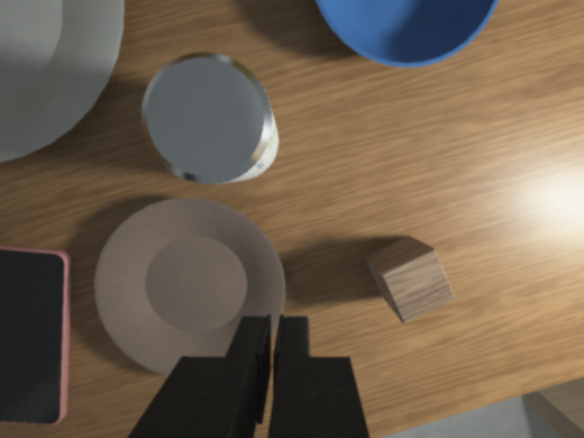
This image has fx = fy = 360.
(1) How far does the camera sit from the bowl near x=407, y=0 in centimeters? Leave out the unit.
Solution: 29
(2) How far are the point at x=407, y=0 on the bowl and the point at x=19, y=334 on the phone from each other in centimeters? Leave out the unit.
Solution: 42
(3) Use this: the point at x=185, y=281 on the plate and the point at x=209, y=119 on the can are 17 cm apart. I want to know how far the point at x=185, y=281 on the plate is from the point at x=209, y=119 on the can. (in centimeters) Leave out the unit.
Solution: 17
